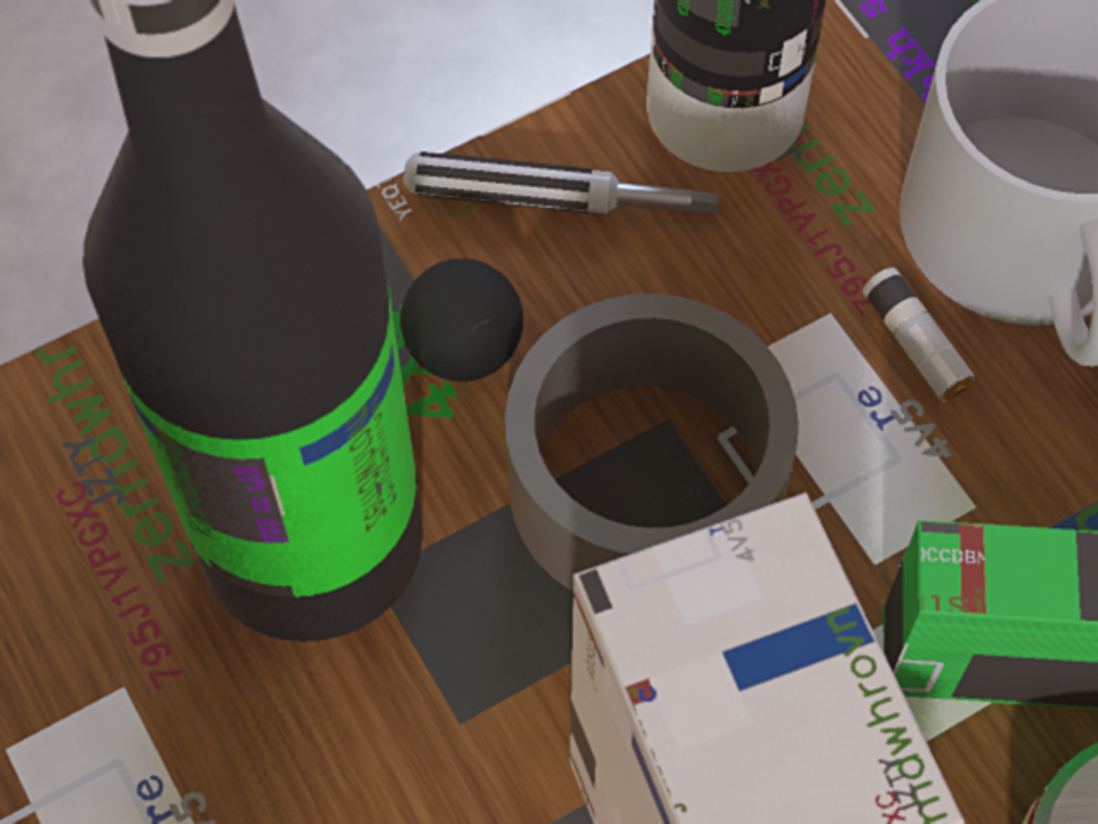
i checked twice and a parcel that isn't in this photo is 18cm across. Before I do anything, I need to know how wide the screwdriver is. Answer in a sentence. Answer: The physical width of the screwdriver comes out to 1.6cm.
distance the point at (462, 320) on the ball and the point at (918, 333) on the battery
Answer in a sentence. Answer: The 3D distance between the point at (462, 320) on the ball and the point at (918, 333) on the battery comes to 16cm.
